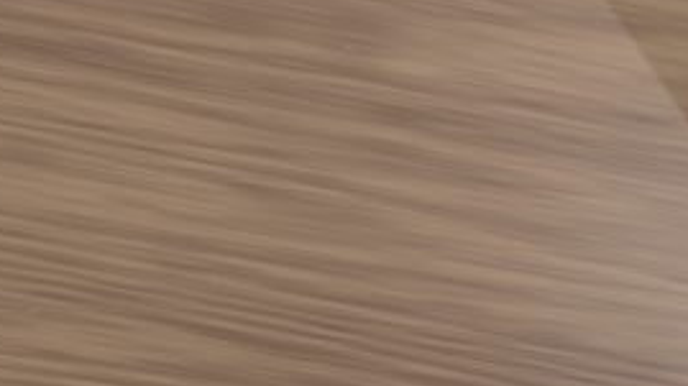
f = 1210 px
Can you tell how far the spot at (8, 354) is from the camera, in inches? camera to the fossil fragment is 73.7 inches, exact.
~15.5 inches
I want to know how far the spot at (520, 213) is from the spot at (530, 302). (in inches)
~1.4 inches
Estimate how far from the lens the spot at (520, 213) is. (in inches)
~14.8 inches
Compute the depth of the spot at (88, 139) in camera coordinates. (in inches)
~13.8 inches
